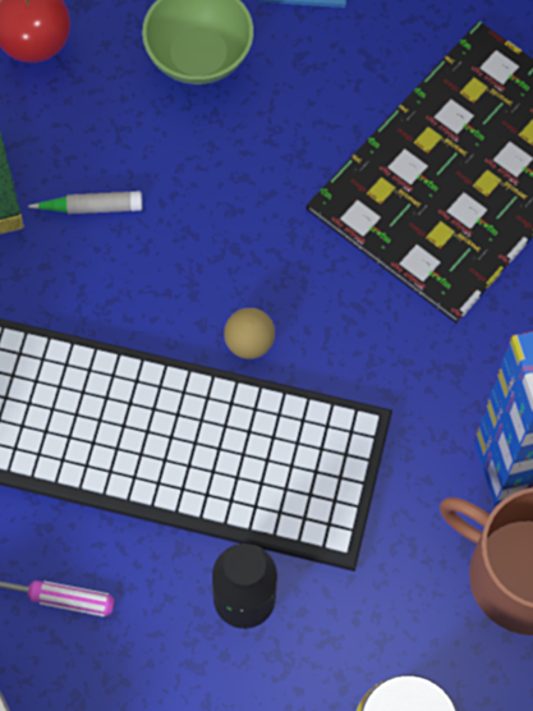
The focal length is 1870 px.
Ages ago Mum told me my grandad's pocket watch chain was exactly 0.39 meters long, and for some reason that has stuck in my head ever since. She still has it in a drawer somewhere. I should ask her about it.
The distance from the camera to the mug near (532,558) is 1.42 meters.
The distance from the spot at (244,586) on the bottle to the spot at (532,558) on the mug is 0.24 meters.
